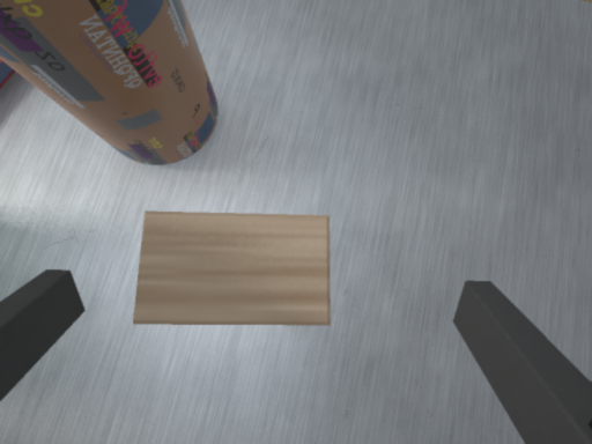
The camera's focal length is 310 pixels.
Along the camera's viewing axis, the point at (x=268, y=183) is 14.4 centimetres out.
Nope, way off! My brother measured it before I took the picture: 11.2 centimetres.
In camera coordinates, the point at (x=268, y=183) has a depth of 11.2 centimetres.
